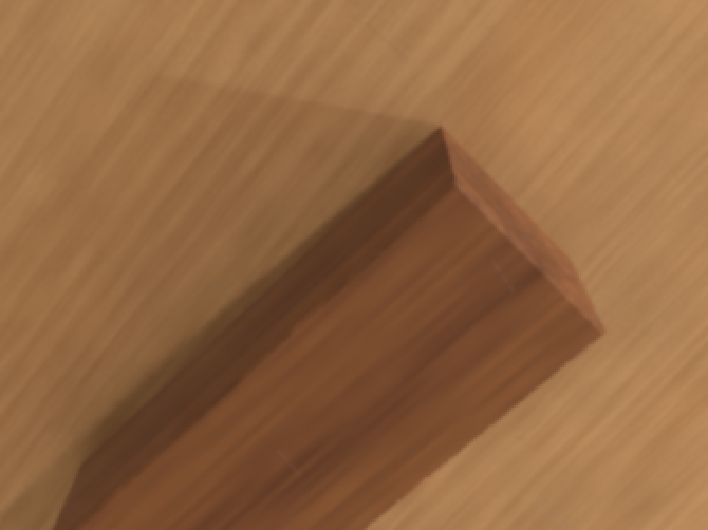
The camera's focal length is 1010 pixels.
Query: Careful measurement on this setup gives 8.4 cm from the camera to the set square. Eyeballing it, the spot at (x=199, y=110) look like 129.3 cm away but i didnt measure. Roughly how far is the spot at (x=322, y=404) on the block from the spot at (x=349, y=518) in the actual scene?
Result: ~3 cm
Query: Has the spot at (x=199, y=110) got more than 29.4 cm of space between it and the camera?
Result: no
